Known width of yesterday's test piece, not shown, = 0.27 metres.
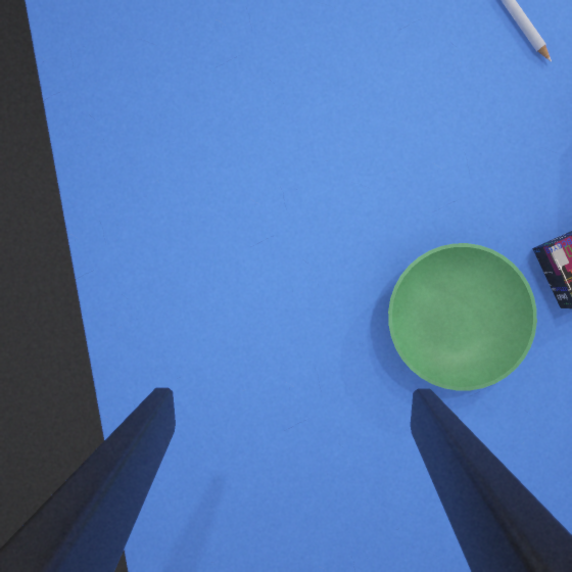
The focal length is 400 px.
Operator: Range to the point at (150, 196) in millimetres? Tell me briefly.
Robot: About 353 mm.
